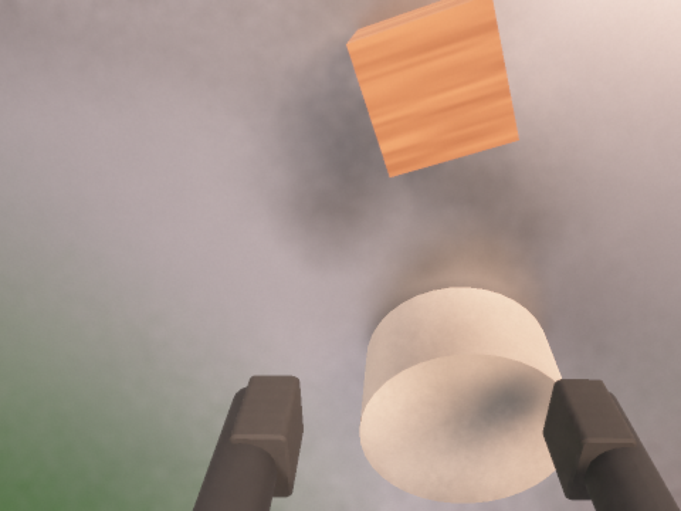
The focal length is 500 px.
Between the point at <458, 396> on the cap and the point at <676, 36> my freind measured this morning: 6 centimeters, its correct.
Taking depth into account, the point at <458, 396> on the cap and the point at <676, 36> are 6 centimeters apart.
